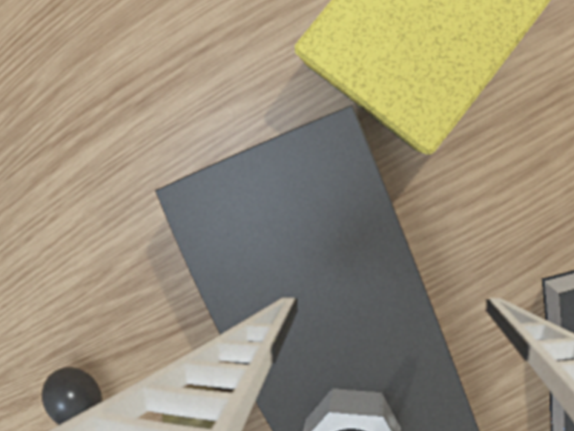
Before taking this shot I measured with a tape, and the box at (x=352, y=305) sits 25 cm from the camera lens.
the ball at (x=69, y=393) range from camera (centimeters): 31
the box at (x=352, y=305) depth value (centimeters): 25
